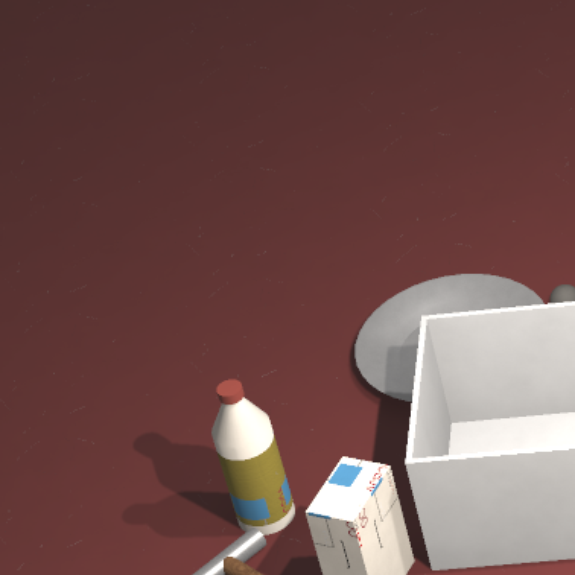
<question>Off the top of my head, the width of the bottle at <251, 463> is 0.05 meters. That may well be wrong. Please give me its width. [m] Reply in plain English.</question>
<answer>roughly 0.07 meters</answer>
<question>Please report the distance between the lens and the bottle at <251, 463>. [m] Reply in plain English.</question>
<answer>I'd say 3.65 meters.</answer>
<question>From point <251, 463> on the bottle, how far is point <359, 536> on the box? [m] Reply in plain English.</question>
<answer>That's roughly 0.21 meters.</answer>
